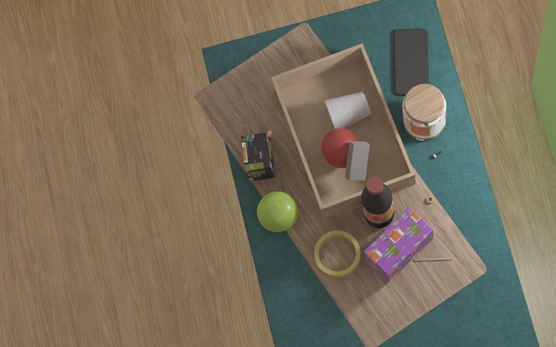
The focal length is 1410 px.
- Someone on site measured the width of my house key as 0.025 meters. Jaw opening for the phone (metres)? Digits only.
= 0.07
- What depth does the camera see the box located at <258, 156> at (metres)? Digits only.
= 2.84
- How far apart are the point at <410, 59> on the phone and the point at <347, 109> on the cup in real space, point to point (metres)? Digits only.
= 0.19
